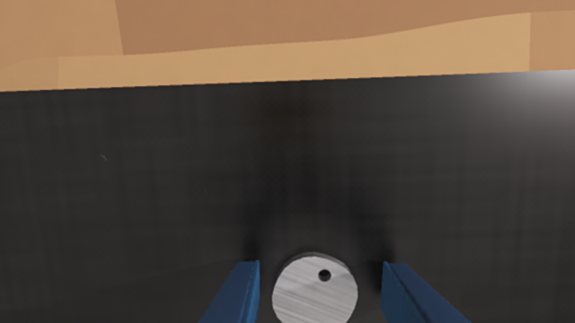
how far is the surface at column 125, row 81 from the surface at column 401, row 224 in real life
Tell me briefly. Around 0.091 m.
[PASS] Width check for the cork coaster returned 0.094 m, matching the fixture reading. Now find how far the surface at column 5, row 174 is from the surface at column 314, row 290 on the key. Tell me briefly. Around 0.098 m.
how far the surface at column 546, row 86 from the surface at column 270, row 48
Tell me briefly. Just about 0.079 m.
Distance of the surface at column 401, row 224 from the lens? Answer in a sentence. Its depth is about 0.099 m.
